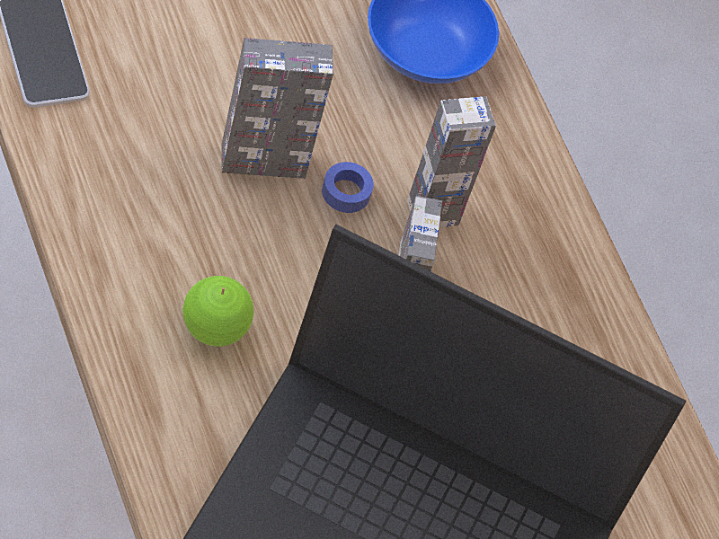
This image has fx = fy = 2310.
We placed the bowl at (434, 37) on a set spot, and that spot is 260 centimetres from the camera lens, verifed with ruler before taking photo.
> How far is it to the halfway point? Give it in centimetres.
That would be 130cm.
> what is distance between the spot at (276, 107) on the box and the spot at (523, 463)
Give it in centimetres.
Straight line: 44cm.
